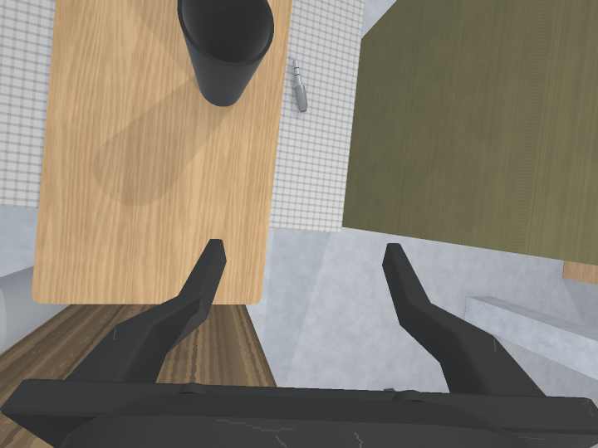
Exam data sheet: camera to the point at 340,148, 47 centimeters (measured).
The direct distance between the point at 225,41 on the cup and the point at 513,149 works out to 68 centimeters.
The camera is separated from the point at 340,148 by 47 centimeters.
